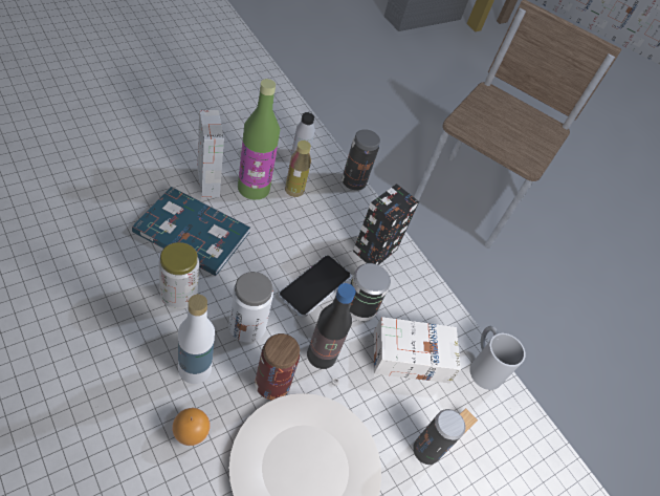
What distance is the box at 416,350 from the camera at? It's 118.2 cm away.
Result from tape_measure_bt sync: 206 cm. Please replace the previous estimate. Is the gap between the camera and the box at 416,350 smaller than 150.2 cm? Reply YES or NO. NO
